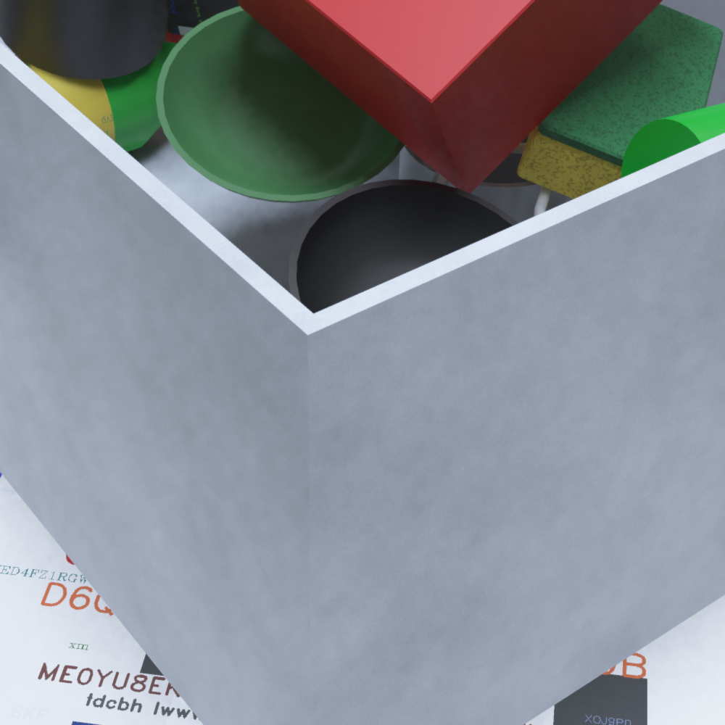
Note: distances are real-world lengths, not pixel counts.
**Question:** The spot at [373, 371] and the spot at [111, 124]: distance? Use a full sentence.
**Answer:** Going straight from the spot at [373, 371] to the spot at [111, 124] covers 43.5 cm.

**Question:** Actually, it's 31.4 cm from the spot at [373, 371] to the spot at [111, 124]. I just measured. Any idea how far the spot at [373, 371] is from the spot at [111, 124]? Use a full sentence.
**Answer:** In the real scene, the spot at [373, 371] and the spot at [111, 124] are separated by 31.4 cm, point to point.

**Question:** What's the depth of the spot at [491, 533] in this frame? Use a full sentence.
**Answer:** The spot at [491, 533] has a depth from the camera of 32.8 cm.

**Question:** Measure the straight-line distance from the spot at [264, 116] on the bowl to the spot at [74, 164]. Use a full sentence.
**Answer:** The 3D distance between the spot at [264, 116] on the bowl and the spot at [74, 164] comes to 18.1 cm.

